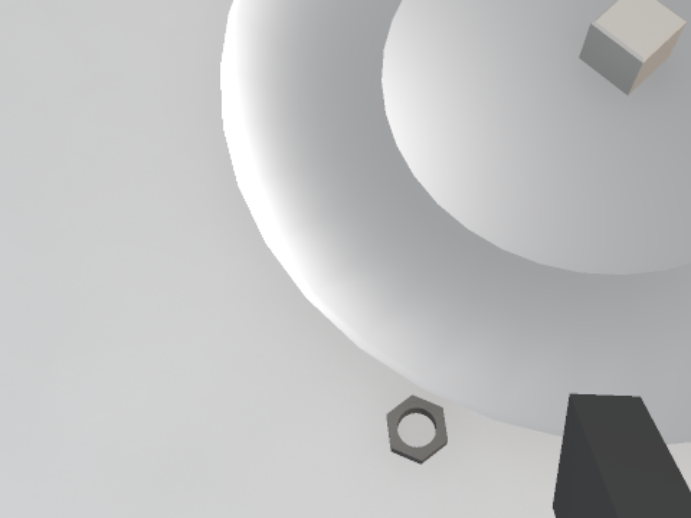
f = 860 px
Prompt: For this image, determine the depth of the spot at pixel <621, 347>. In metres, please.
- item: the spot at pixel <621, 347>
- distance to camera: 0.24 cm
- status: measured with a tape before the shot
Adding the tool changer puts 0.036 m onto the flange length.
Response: 0.24 cm can't be right. It looks like about 0.242 m.

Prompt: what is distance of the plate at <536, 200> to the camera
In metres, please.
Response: roughly 0.267 m

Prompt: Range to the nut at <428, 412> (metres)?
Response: roughly 0.242 m

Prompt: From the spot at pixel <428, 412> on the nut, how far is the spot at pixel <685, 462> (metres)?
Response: roughly 0.073 m

